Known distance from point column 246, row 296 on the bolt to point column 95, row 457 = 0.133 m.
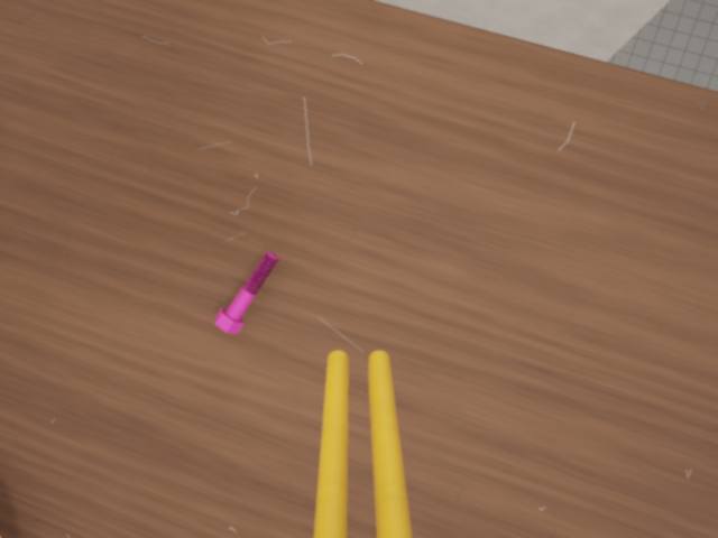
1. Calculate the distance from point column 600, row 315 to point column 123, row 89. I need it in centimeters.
27.1
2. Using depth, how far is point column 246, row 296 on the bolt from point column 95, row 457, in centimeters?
13.3
